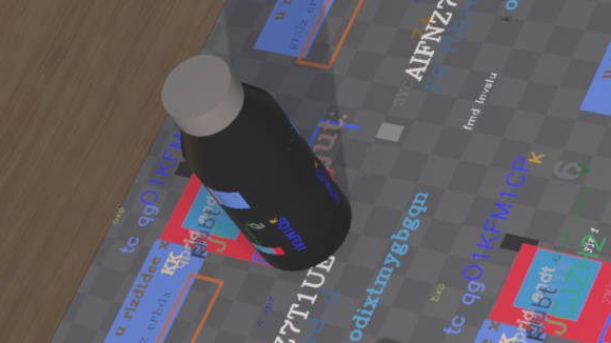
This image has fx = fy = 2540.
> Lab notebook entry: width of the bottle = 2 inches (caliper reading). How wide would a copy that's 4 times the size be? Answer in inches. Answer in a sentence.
Going by the figure you gave, it's 8 inches.
